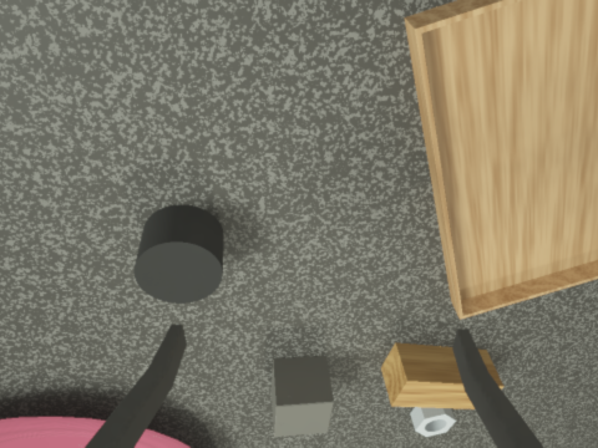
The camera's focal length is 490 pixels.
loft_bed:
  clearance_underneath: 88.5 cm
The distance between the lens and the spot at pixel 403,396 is 28.8 cm.
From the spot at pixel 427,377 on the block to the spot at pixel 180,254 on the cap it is 16.7 cm.
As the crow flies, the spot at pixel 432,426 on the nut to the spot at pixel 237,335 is 17.2 cm.
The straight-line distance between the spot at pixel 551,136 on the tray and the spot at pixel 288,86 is 12 cm.
